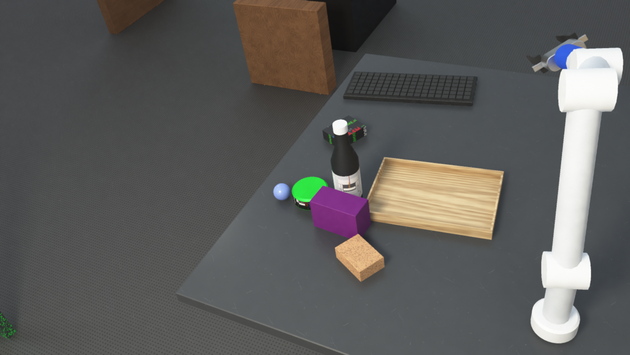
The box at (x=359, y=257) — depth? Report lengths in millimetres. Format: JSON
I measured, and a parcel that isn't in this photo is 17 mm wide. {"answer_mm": 1198}
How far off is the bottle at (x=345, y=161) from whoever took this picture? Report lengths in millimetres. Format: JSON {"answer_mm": 1245}
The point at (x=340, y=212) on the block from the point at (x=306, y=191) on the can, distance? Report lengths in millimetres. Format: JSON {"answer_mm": 149}
